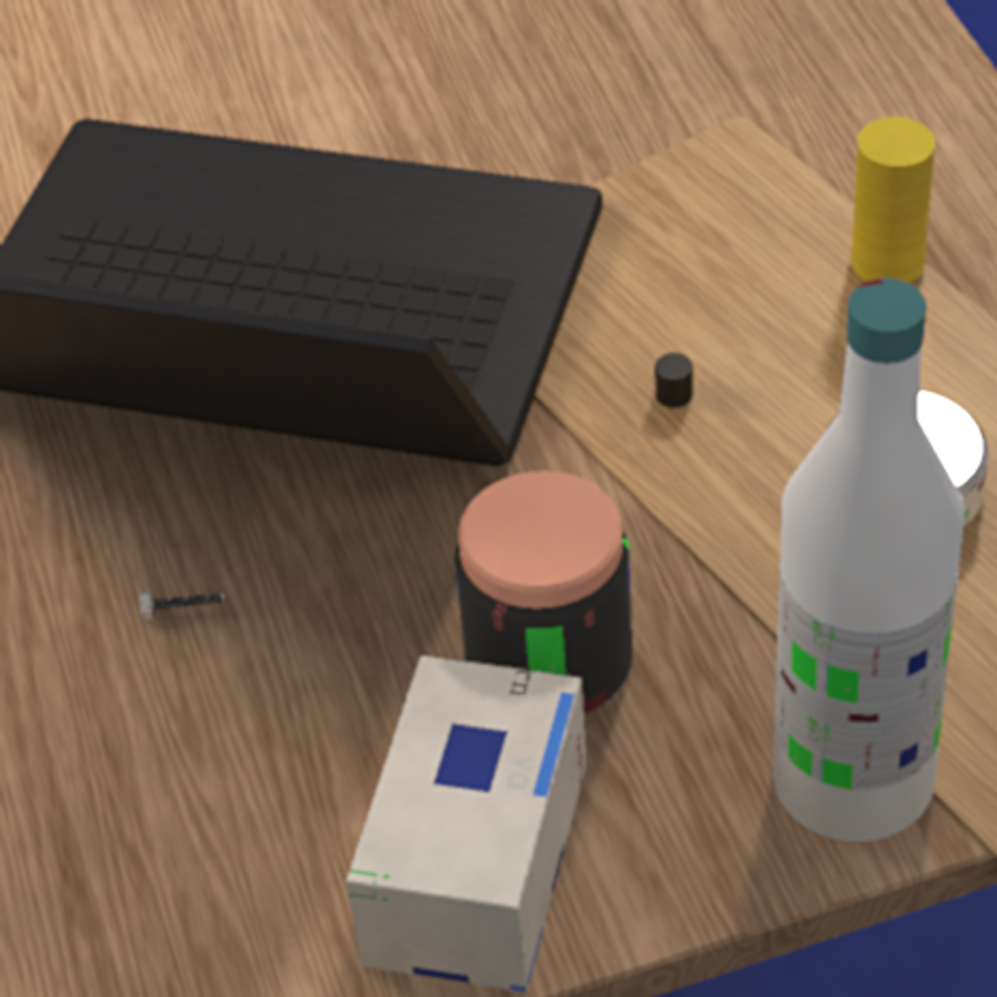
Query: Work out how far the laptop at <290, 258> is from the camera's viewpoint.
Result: 141.7 cm
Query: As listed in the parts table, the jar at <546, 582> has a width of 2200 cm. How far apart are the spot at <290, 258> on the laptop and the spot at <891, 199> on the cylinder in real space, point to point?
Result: 33.9 cm
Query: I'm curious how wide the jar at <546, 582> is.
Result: About 7.9 cm, going by the photo. Is 2200 cm a typo?
